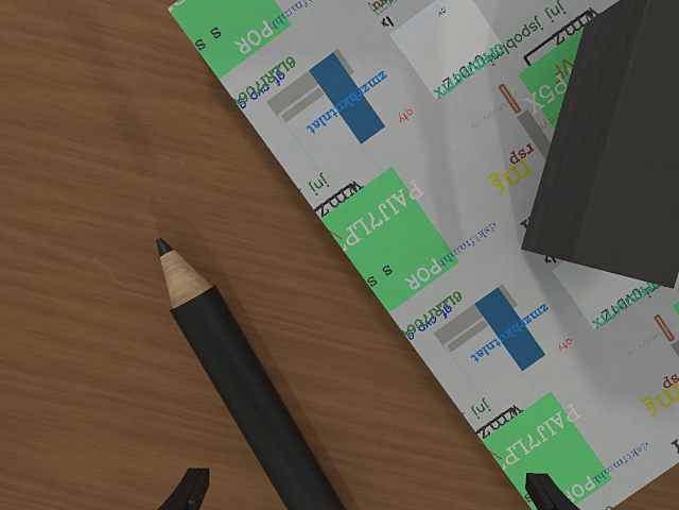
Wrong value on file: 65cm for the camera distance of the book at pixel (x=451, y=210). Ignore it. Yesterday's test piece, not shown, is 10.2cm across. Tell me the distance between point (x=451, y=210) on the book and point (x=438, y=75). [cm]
Looks like 4.5cm.
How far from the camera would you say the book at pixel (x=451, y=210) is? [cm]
Its depth is about 19.6cm.
